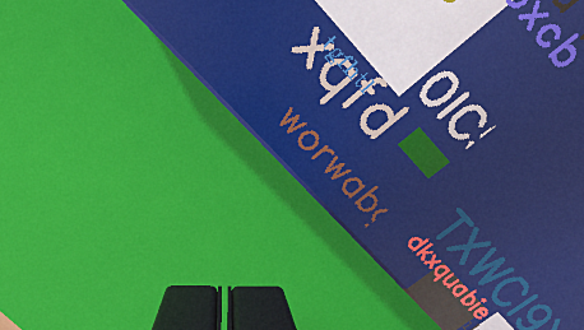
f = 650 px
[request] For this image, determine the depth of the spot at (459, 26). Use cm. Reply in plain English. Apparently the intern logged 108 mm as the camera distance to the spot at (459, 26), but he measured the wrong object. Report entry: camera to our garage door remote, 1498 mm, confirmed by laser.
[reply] Estimated at 8.9 cm.
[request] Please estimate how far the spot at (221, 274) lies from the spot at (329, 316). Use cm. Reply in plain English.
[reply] approx 3 cm
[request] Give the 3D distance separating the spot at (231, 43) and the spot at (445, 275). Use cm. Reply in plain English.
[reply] They're about 4.8 cm apart.
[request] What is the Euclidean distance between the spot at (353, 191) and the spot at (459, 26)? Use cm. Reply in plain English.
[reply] Close to 2.7 cm.
